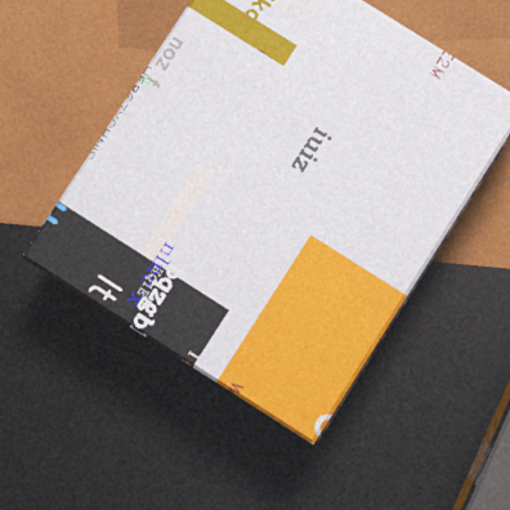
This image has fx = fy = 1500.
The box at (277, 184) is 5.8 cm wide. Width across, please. 5.8 cm.
